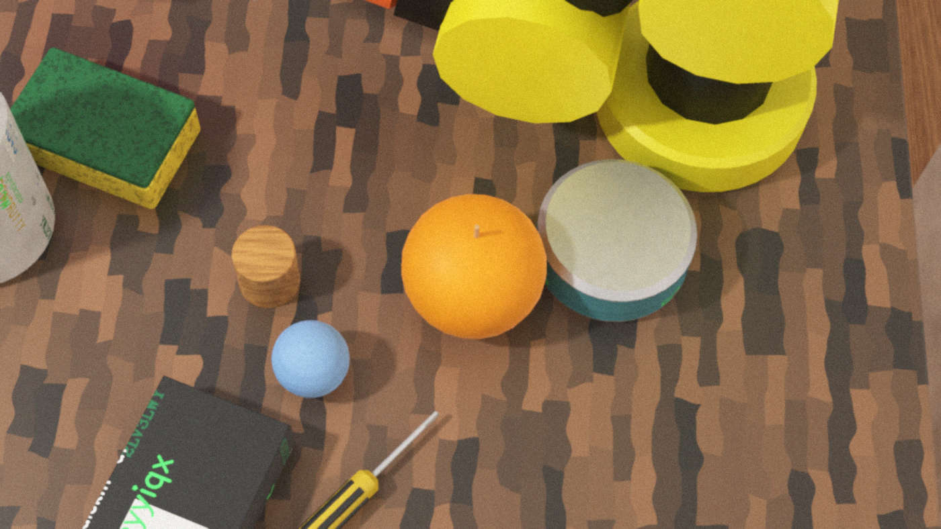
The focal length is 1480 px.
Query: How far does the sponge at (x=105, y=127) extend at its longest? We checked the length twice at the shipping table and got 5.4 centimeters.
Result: 5.4 centimeters
